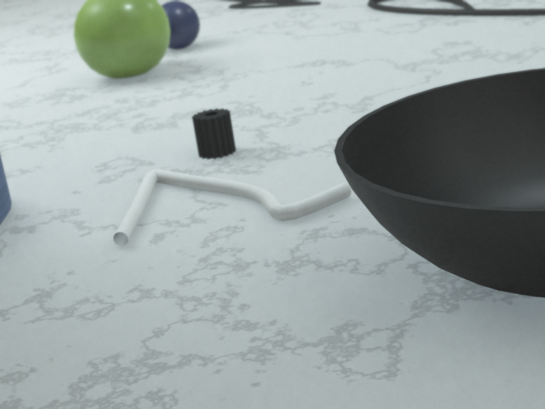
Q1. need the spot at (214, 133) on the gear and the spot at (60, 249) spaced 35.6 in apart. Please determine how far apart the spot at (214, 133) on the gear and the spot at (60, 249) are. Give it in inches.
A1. The distance is about 5.1 in.

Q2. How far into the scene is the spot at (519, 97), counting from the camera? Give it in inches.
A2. Approximately 18.9 in.

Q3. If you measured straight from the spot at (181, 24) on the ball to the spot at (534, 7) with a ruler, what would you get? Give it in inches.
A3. That's roughly 11 in.

